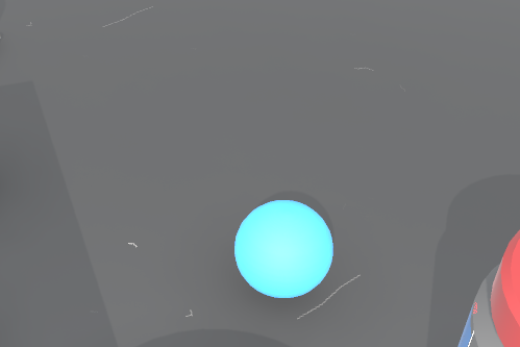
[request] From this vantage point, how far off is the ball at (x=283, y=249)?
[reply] ~33.1 cm
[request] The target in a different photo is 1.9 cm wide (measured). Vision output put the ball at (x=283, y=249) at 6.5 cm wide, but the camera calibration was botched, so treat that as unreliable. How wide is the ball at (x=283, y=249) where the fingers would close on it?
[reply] ~3.9 cm
